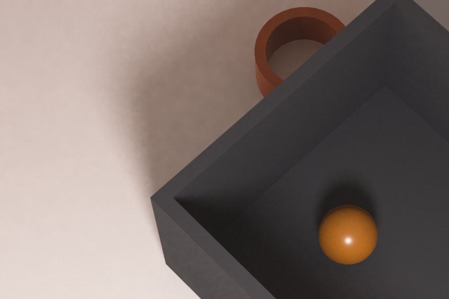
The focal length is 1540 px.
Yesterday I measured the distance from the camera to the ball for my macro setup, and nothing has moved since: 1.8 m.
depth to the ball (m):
1.8
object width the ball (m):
0.07
